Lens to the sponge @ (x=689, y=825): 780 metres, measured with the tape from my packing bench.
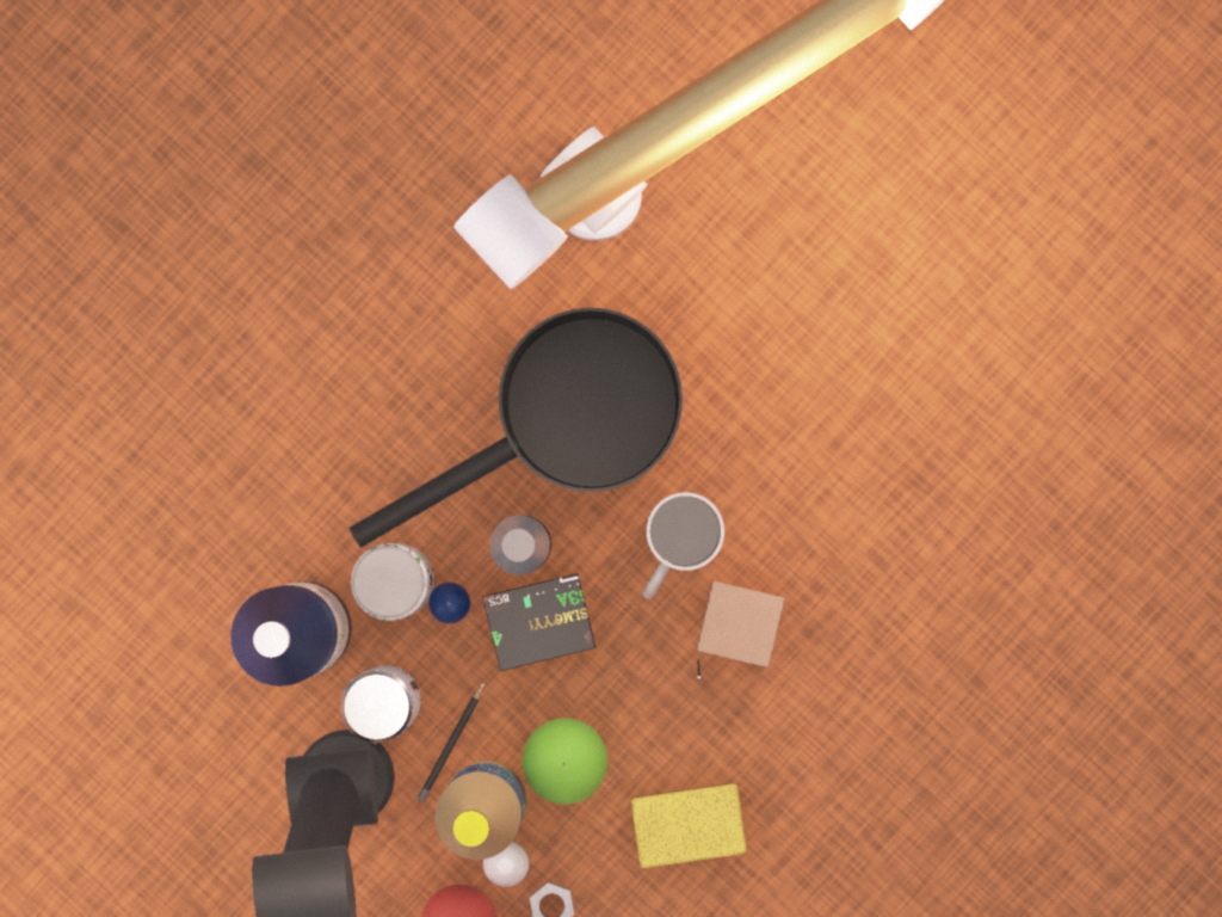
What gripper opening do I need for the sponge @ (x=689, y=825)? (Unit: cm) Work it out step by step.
780 metres can't be right, so I'll go by the picture.
Distance from the camera: about 330.5 cm
Edge pixels: (683, 791), (693, 859)
Size in pixels = sqrt((693 - 683)^2 + (859 - 791)^2) = 69 px
Focal length: about 3520 px
Actual size = distance from the camera * size in pixels / focal length = 330.5 * 69 / 3520 = 6.5 cm
